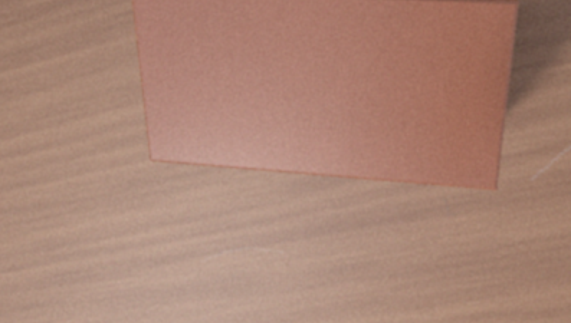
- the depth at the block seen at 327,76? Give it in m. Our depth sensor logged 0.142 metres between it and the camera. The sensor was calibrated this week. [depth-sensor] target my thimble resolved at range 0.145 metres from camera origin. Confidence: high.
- 0.142 metres
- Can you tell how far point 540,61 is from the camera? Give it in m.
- about 0.179 metres
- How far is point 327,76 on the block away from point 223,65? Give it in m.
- about 0.025 metres
